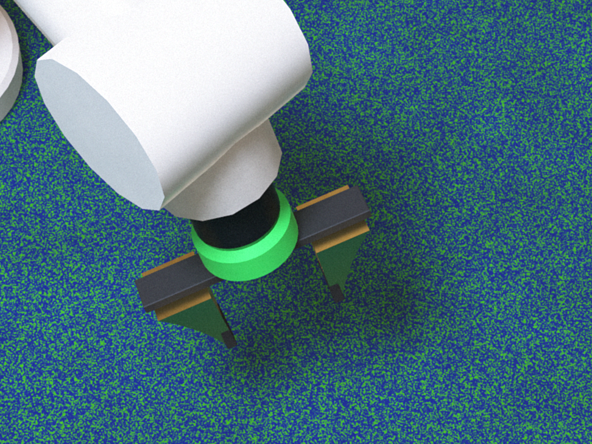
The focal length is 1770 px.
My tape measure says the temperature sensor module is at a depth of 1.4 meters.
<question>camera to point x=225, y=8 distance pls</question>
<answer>0.826 meters</answer>
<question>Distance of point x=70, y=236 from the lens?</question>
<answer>1.177 meters</answer>
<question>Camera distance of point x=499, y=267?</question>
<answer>1.181 meters</answer>
